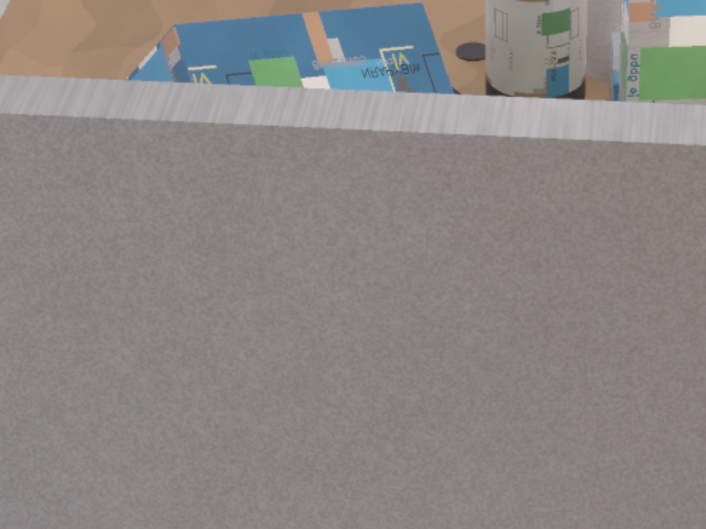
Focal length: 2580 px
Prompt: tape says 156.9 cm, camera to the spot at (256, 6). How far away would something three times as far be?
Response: That would be 470.7 cm.

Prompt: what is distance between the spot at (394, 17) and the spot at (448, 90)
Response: I get 4.6 cm.

